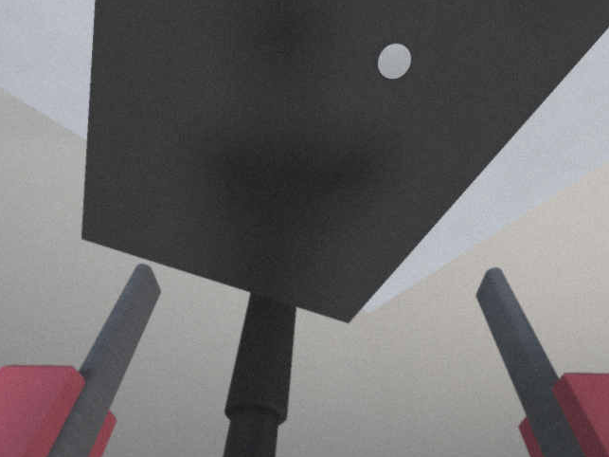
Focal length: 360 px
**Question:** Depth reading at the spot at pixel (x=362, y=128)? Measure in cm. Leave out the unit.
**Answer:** 25.3

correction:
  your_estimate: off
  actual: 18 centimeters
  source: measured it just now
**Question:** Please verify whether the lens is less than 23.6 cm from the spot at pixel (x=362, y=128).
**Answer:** Yes.

